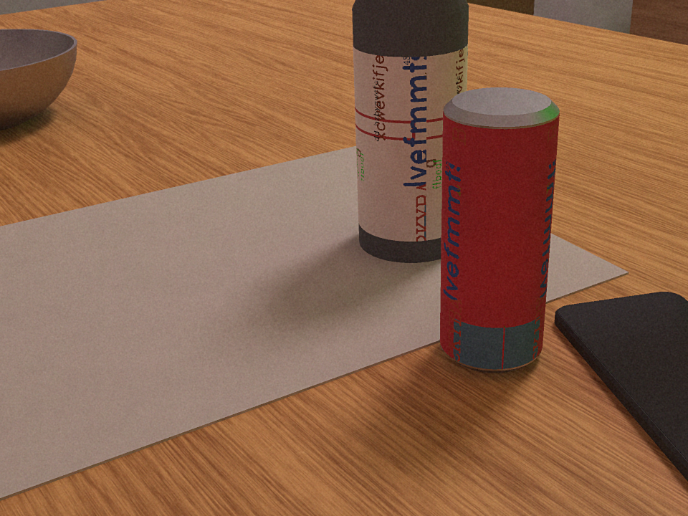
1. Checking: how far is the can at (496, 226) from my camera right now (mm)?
408mm
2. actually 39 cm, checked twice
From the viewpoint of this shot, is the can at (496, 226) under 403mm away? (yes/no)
Yes
